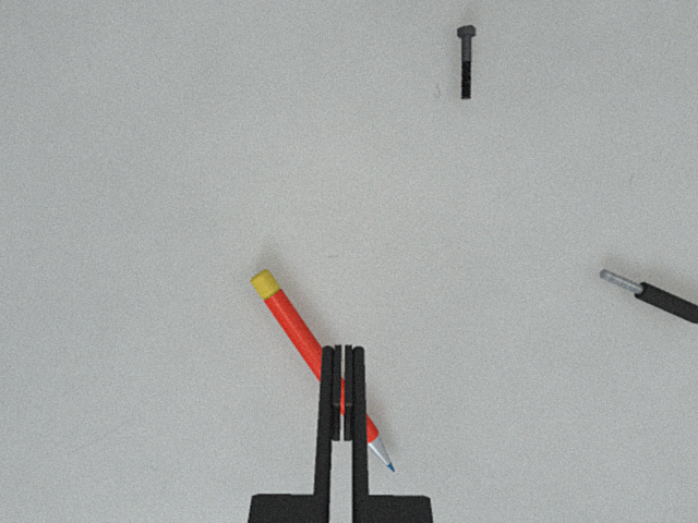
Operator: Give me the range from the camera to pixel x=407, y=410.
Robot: 21.9 cm
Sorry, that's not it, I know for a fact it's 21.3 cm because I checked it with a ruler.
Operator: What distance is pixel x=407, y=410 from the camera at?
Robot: 21.3 cm
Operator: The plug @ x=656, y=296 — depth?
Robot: 20 cm
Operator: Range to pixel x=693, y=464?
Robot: 21.9 cm
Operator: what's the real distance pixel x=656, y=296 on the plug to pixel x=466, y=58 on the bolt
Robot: 11.7 cm
